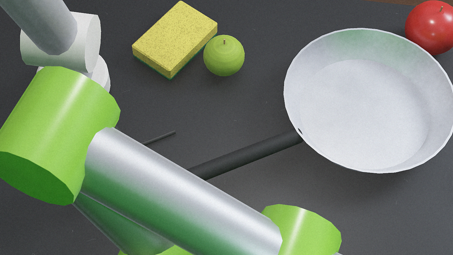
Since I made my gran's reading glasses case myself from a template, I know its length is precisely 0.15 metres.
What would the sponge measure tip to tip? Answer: Around 0.117 metres, longest side.
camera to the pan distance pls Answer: The depth is 1.004 metres.
